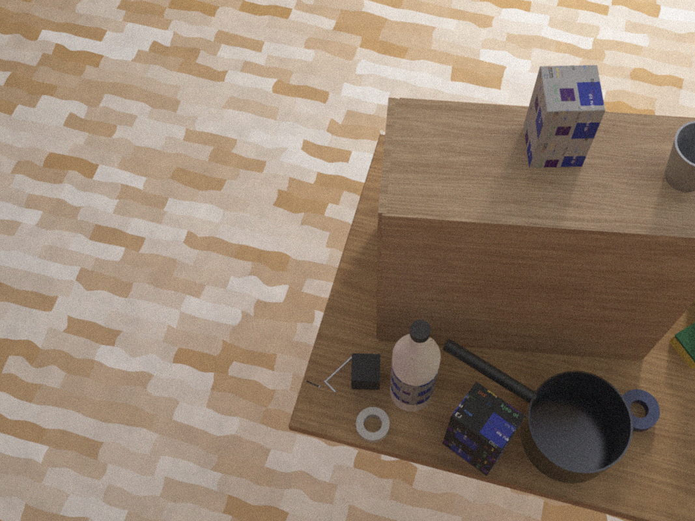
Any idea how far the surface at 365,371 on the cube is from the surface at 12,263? Somewhere around 1.317m.
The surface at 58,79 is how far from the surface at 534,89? The distance is about 1.937m.
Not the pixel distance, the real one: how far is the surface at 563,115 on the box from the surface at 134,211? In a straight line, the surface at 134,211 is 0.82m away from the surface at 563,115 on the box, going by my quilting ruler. Using the given value, 0.82m.
